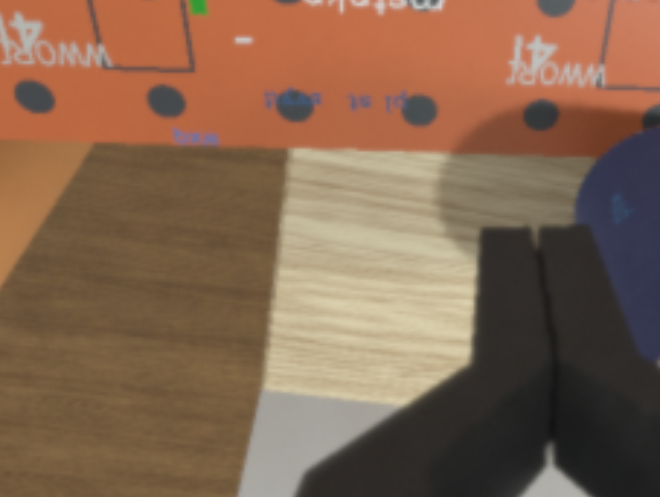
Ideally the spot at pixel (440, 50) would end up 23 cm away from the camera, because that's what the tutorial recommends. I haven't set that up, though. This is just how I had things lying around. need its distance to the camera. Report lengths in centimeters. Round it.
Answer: 27 cm
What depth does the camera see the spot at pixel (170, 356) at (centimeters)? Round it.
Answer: 145 cm
